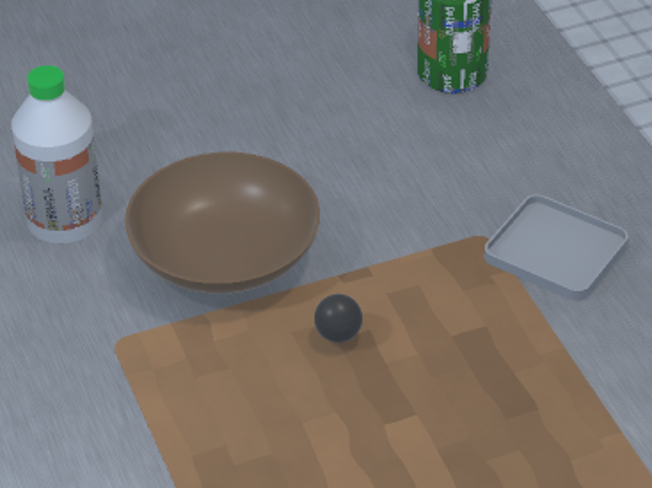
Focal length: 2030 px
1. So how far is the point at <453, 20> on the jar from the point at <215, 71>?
0.24 metres
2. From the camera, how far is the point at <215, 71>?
1.92 metres
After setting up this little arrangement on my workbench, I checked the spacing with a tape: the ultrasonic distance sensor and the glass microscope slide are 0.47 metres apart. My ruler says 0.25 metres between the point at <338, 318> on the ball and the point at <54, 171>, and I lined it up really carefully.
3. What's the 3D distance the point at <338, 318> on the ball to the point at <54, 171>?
0.25 metres
